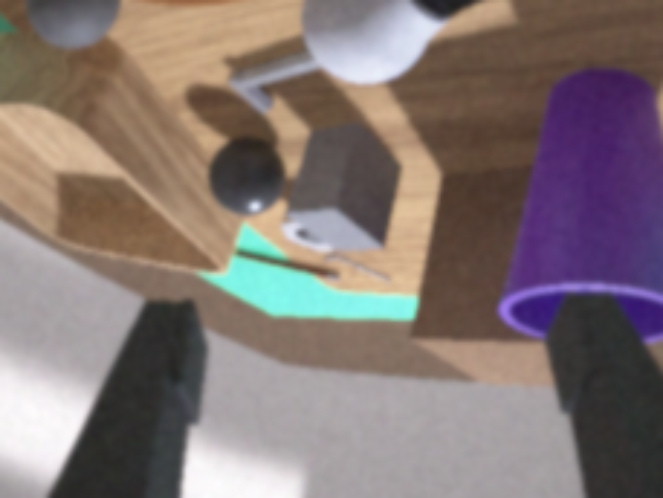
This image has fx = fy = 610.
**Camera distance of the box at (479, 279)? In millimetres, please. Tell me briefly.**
Around 275 millimetres.

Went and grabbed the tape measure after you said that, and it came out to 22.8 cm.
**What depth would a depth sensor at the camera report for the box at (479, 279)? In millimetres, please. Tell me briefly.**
According to the information above, 228 millimetres.

